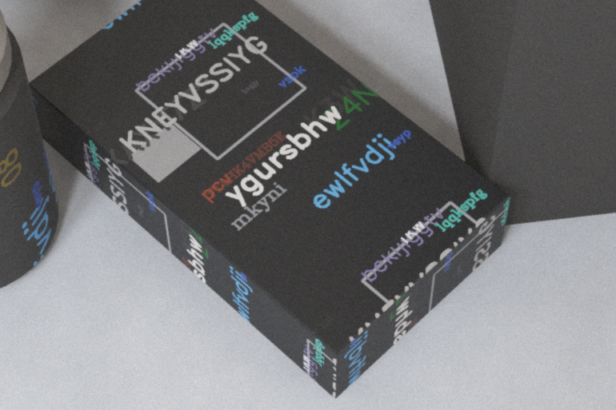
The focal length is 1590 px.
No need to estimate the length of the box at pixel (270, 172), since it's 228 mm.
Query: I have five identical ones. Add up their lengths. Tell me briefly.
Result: That comes to 1140 mm.
